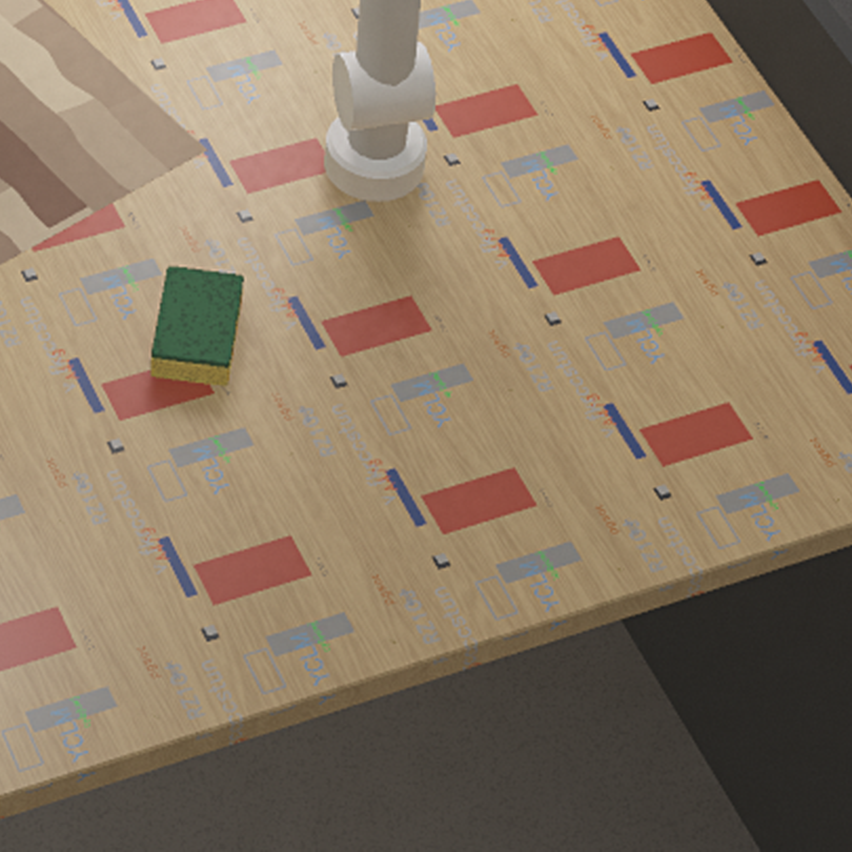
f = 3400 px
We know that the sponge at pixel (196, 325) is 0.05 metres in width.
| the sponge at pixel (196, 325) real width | 0.05 metres |
